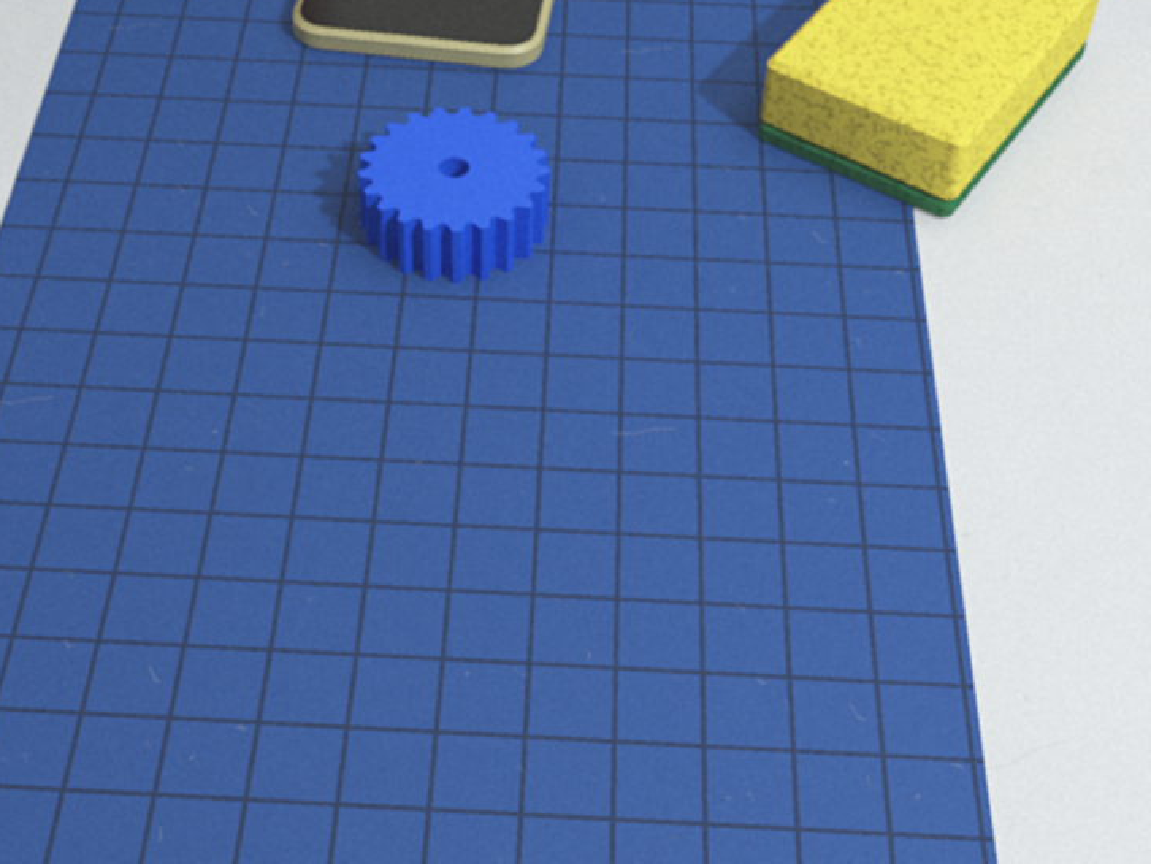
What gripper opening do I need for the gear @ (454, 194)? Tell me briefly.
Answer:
Approximately 5 centimetres.
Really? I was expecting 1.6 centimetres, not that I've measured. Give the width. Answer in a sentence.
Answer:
I'd put it at 5 centimetres.
